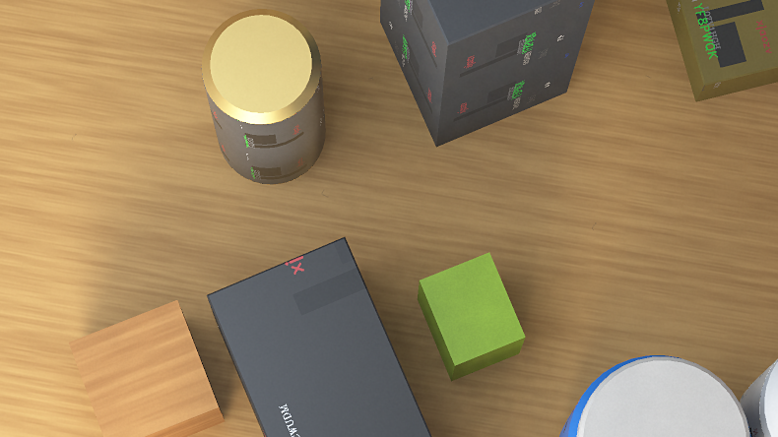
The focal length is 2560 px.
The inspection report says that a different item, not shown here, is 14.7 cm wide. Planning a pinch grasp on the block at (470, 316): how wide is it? 3.9 cm
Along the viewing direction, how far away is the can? 112.7 cm
